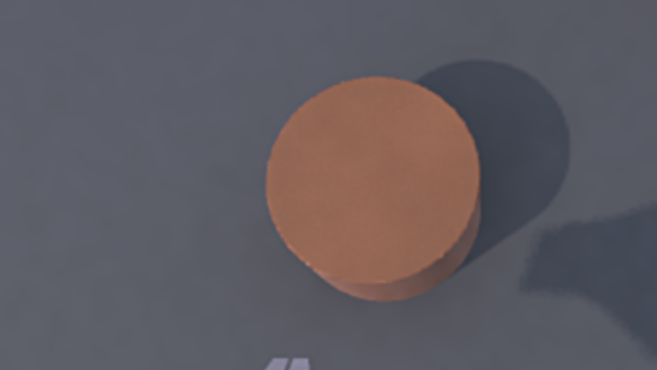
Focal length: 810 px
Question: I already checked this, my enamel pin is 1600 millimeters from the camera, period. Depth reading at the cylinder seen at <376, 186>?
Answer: Somewhere near 202 millimeters.

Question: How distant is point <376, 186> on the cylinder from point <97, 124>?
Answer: ~101 millimeters

